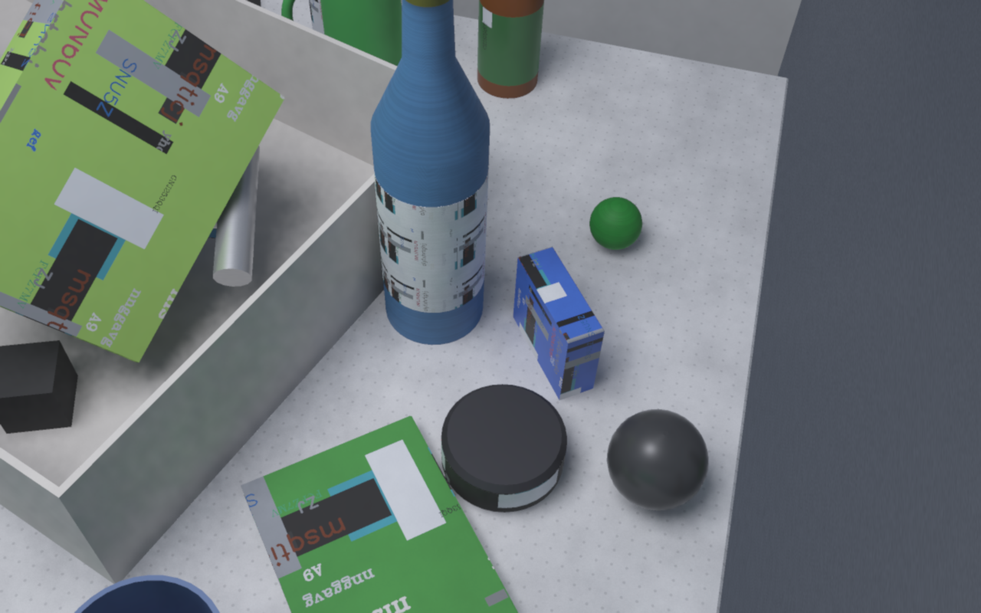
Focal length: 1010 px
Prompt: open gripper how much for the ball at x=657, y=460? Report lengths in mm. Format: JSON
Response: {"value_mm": 64}

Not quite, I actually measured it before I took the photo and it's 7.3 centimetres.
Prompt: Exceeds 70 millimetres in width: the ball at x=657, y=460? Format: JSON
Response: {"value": true}

